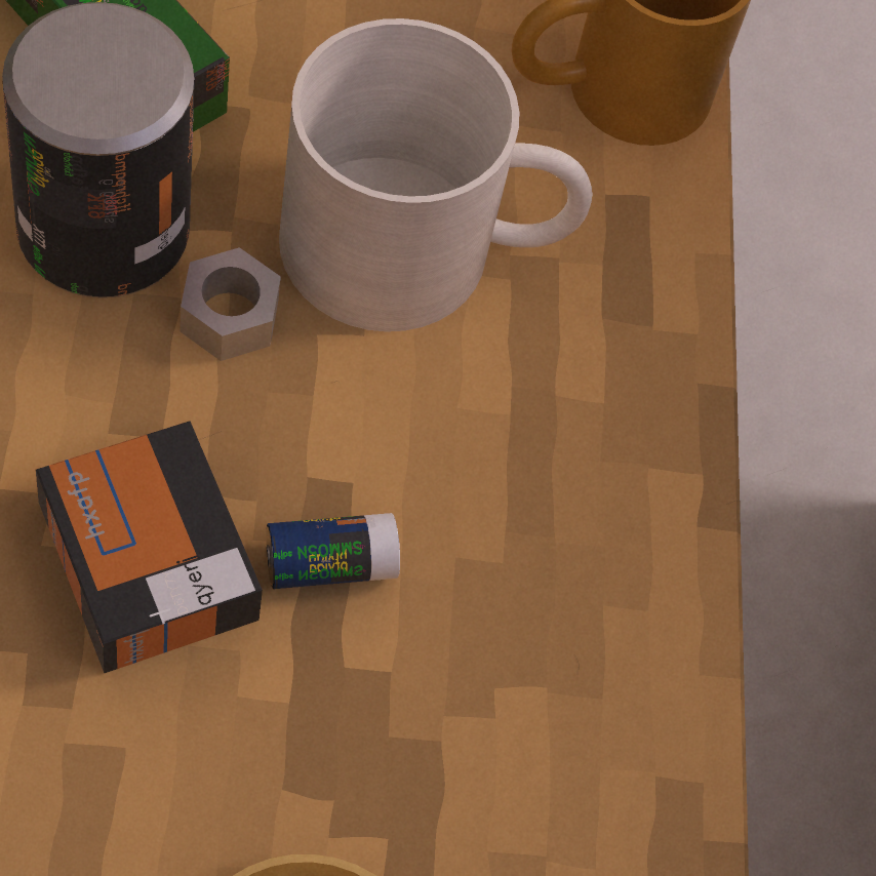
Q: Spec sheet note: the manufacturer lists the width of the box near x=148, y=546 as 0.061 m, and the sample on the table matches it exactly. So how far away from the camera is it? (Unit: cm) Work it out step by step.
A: True span ≈ 6.1 cm (from the question)
Opposite edges: (66, 575), (229, 513)
Apparent span = √((229 - 66)² + (575 - 513)²) = 174 px
Focal length ≈ 2160 px
Distance from the camera = focal length × true span / apparent span = 2160 × 6.1 / 174 = 75.7 cm
